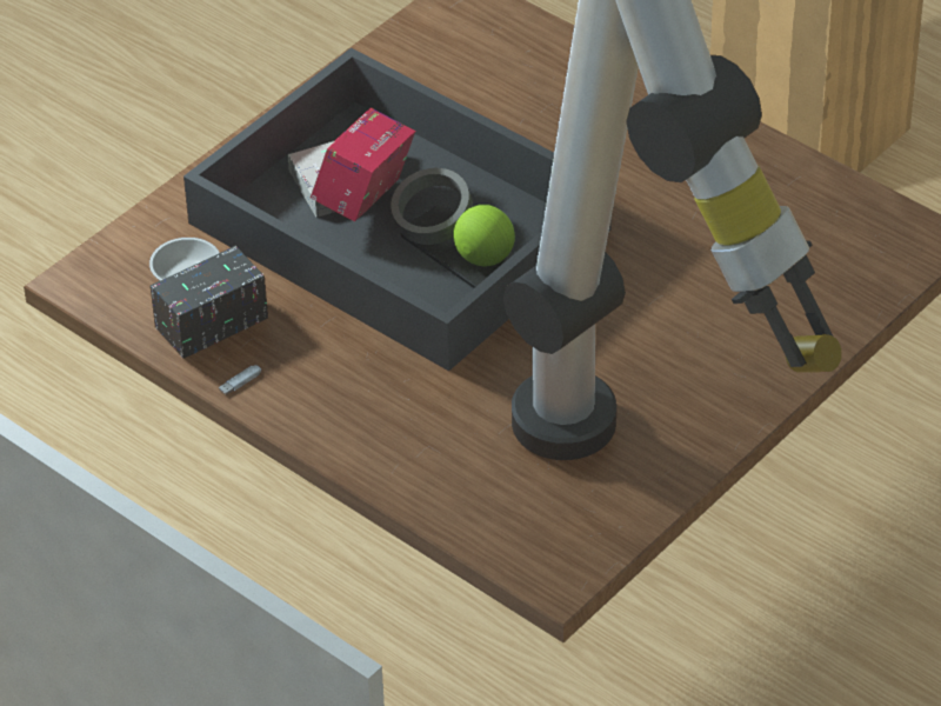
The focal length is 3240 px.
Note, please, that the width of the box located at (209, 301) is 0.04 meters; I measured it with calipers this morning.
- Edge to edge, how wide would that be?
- 0.04 meters wide.
